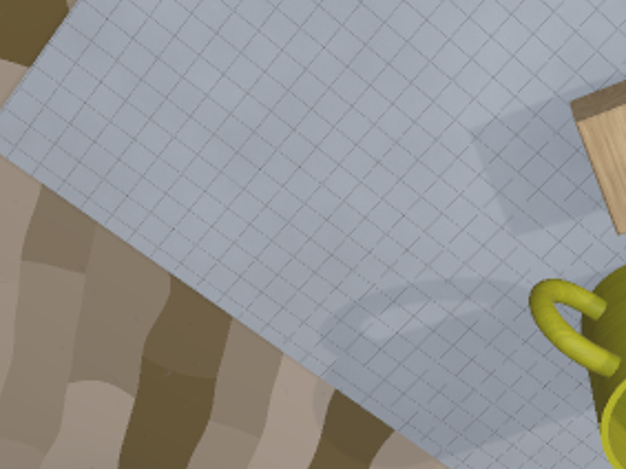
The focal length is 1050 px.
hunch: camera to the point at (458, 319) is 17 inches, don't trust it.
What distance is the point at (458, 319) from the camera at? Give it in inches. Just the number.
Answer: 18.3
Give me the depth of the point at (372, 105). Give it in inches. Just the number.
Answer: 16.8
